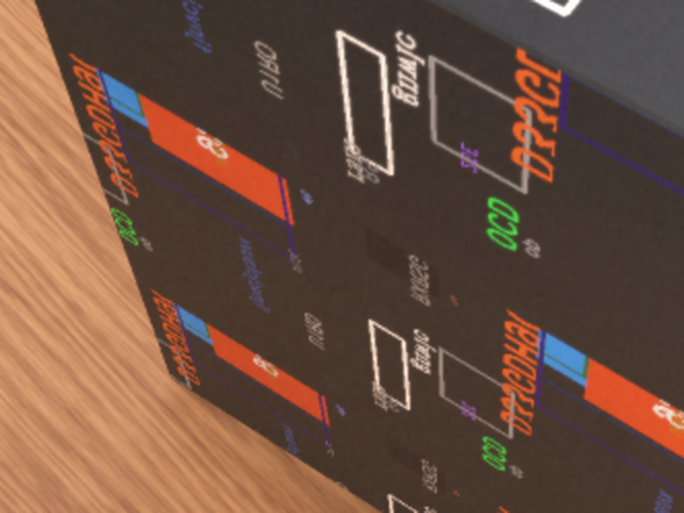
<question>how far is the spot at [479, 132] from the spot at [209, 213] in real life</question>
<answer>125 millimetres</answer>
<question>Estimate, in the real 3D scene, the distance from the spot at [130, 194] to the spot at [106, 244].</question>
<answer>138 millimetres</answer>
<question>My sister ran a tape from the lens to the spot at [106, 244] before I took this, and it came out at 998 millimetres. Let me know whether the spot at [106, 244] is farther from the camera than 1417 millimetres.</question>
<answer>no</answer>
